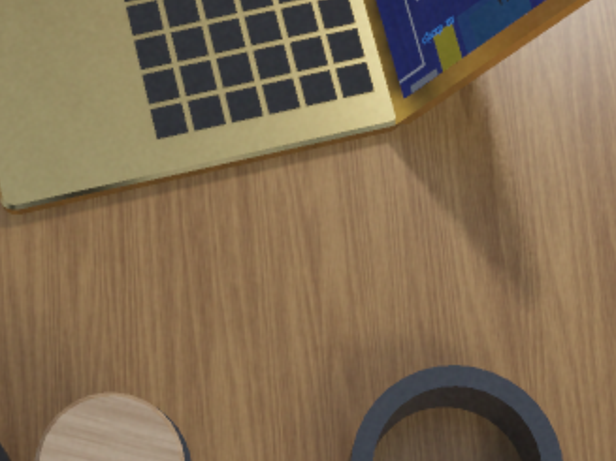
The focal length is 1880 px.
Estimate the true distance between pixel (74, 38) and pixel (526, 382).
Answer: 28.2 centimeters
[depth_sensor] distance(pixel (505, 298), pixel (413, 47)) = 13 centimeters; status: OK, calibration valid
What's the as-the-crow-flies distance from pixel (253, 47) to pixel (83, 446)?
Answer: 27.2 centimeters
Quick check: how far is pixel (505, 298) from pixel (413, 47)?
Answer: 13 centimeters
